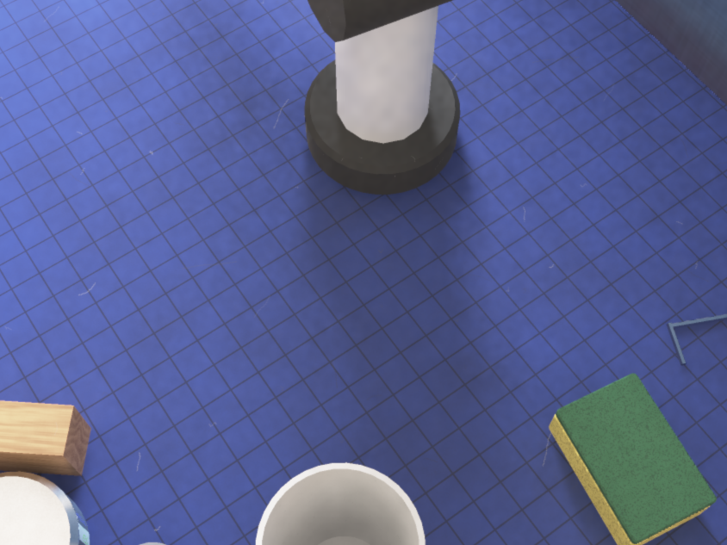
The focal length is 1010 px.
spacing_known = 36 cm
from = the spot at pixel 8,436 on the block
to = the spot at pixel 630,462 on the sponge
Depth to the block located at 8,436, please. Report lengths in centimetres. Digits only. 58.1
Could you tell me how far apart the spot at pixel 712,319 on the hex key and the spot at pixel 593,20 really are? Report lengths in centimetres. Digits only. 26
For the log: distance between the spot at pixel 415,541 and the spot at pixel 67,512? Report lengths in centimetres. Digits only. 20.4
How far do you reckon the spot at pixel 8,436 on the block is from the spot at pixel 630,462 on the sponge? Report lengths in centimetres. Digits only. 36
